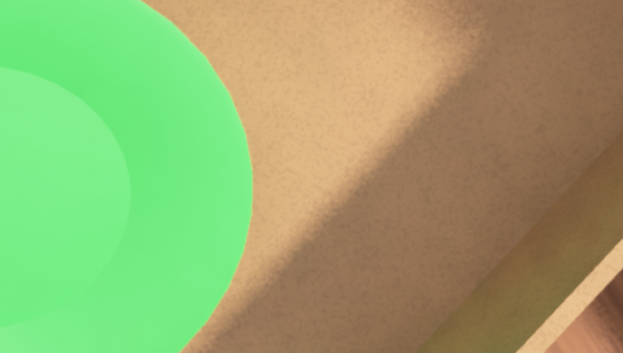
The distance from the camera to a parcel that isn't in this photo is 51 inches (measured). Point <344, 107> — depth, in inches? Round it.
13 inches

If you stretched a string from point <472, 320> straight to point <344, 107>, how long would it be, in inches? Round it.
3 inches

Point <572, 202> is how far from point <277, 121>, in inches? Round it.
4 inches

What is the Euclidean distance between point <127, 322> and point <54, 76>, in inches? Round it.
4 inches

